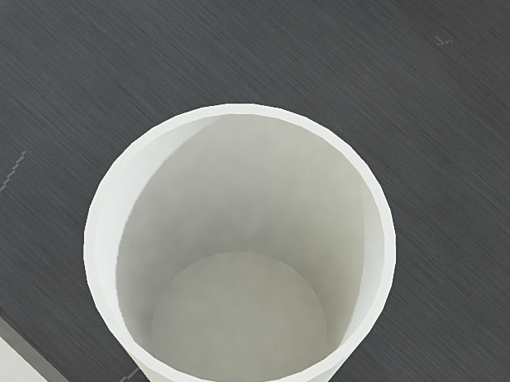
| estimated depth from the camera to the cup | 67.1 cm |
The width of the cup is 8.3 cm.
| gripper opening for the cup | 8.3 cm |
